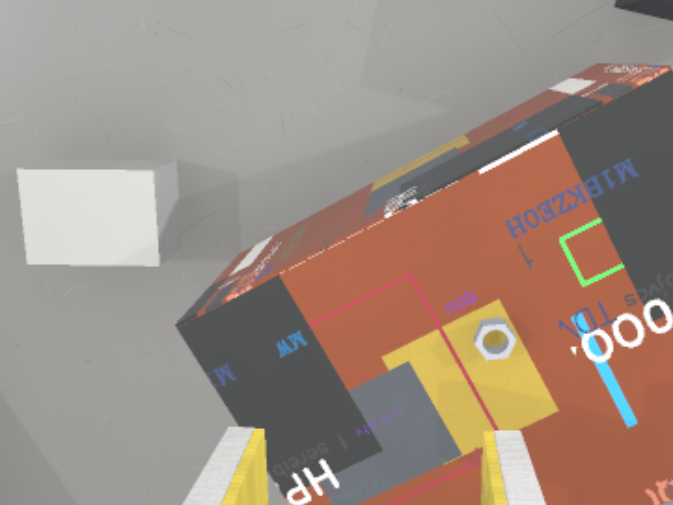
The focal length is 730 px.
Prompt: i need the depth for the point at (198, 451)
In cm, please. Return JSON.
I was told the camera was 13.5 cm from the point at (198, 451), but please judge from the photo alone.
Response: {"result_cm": 29.9}

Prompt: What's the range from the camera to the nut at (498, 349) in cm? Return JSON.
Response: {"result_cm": 19.2}

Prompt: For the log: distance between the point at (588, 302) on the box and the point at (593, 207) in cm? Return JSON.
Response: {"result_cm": 2.6}

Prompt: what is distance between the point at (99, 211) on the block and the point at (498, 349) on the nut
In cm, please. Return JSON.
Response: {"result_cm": 14.2}

